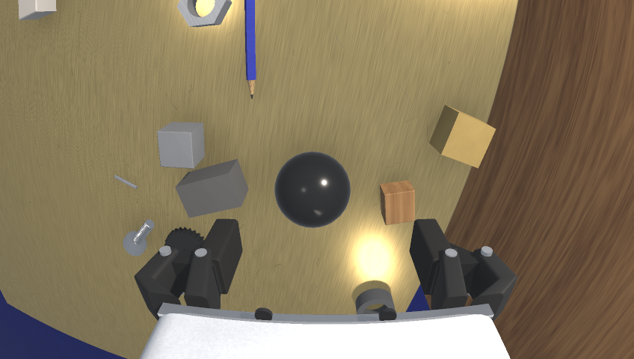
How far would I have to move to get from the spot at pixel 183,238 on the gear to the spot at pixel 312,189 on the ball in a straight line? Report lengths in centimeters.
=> 17.9 centimetres
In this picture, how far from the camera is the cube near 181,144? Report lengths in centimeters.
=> 25.8 centimetres
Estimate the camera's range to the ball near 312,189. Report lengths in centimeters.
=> 24.4 centimetres
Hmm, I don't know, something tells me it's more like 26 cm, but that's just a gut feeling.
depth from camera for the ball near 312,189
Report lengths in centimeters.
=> 24.4 centimetres
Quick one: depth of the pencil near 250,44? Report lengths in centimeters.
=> 24.8 centimetres
